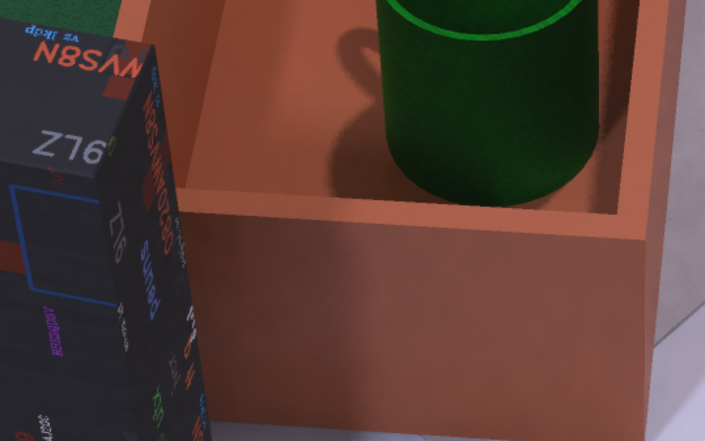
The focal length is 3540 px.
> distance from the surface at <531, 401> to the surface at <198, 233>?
14.3 cm
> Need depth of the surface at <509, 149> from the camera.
135.9 cm
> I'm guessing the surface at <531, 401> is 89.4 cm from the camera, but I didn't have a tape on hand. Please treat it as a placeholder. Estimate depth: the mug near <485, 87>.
133.2 cm
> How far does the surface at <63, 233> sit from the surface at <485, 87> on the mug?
29.8 cm
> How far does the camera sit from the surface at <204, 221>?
124 cm
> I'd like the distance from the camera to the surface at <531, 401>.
129.4 cm
